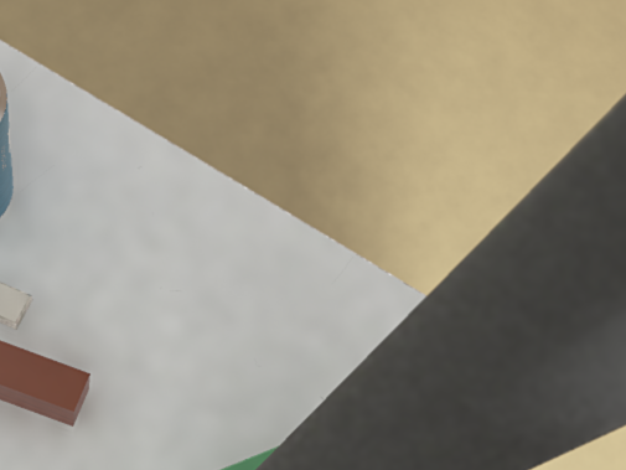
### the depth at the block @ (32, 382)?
70.6 cm.

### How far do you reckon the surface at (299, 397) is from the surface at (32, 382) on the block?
16.3 cm.

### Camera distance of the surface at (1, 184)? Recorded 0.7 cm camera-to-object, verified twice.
That 0.7 cm doesn't fit this picture. I'd estimate 73.6 cm.

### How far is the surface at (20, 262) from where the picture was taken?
76.7 cm.

